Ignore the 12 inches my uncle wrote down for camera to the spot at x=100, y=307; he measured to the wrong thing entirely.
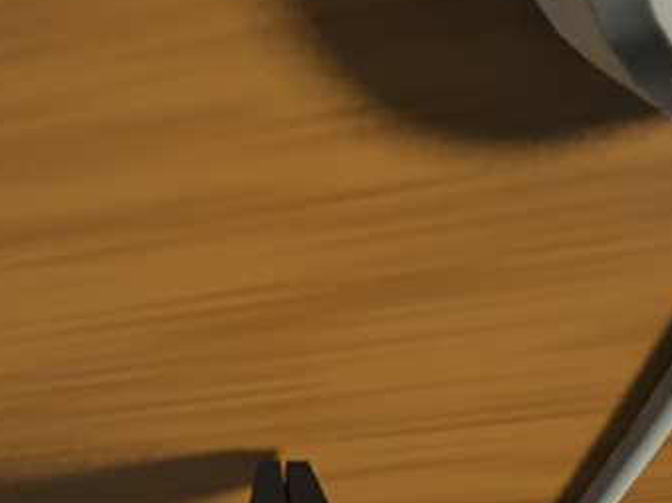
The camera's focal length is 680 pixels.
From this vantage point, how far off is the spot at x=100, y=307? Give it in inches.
5.2 inches
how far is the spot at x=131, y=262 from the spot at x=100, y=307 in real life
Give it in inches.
0.5 inches
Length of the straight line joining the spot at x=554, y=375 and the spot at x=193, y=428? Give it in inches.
3.1 inches
